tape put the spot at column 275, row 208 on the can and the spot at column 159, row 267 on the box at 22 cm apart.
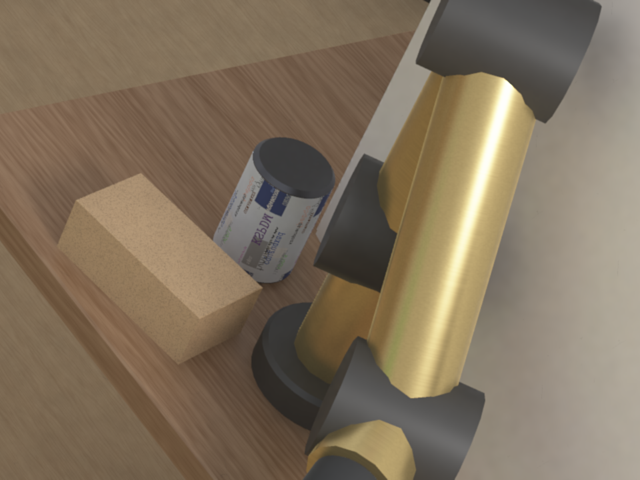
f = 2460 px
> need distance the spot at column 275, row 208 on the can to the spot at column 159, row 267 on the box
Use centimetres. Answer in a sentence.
In the real scene, the spot at column 275, row 208 on the can and the spot at column 159, row 267 on the box are separated by 22 cm, point to point.
